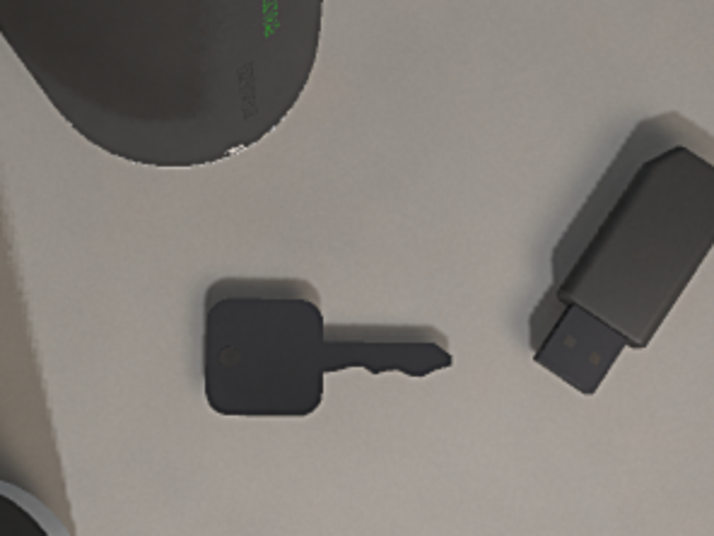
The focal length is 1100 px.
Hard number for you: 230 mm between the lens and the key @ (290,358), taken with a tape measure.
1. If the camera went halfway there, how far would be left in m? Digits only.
0.115
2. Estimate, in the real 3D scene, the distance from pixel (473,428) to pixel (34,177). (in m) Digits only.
0.108
